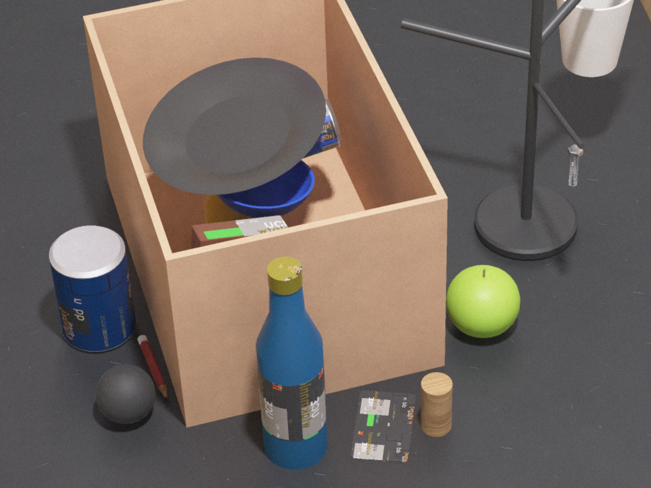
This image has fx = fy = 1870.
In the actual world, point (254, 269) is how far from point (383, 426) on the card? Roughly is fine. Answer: 0.2m
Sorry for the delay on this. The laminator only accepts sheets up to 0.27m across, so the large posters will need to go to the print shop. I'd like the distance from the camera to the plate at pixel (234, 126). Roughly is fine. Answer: 1.9m
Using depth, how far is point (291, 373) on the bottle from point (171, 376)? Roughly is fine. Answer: 0.2m
